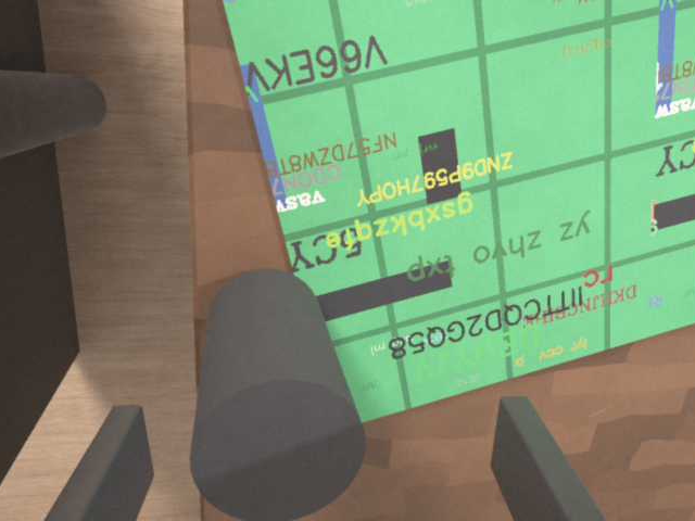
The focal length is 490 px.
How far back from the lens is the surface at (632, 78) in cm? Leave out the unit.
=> 19.6
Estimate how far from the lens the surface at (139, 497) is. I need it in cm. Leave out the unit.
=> 11.5
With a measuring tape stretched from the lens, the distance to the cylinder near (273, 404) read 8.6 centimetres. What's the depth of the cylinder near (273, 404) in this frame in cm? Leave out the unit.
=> 8.6
